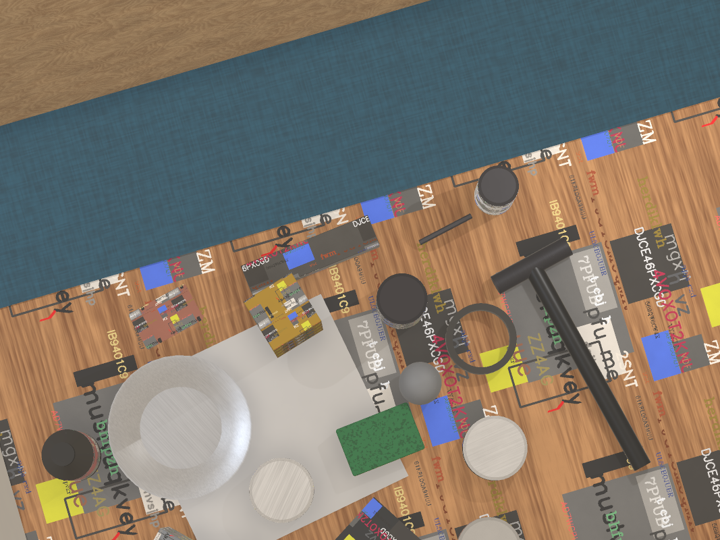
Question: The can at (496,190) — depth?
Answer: about 4.02 m

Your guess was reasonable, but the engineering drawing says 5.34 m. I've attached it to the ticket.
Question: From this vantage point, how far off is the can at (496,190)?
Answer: 5.34 m

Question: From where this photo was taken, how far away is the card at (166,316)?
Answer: about 5.5 m

